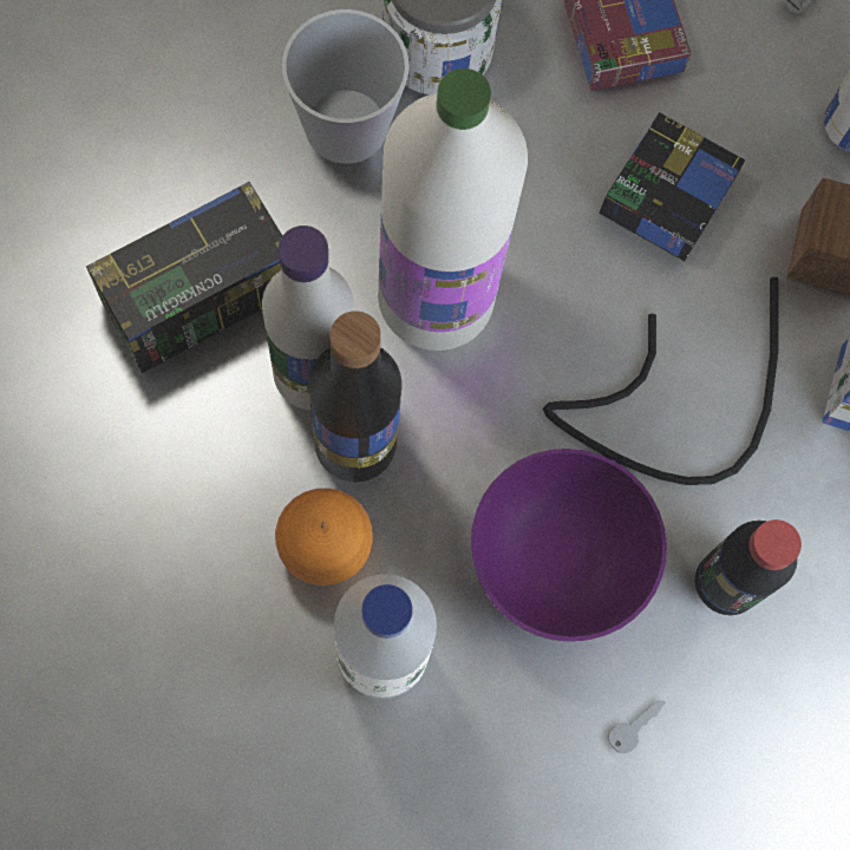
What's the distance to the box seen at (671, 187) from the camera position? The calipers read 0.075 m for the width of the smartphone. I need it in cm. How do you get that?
Physical size ≈ 7.5 cm
Edges: (628, 161), (715, 211)
Apparent size = √((715 − 628)² + (211 − 161)²) = 100 px
Focal length ≈ 1530 px
Depth = focal length × physical size ÷ apparent size = 1530 × 7.5 ÷ 100 = 114.8 cm
